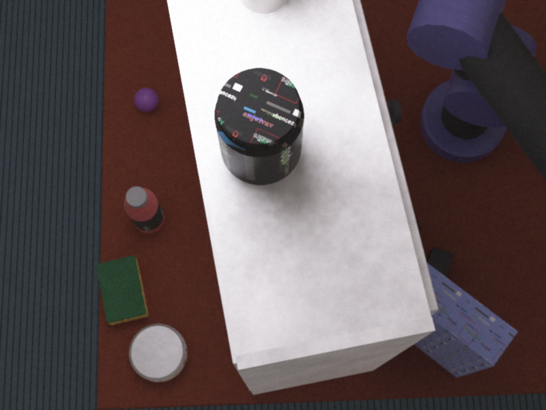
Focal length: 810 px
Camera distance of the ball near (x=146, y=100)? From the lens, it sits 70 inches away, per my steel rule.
70 inches
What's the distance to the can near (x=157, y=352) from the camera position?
roughly 64.3 inches
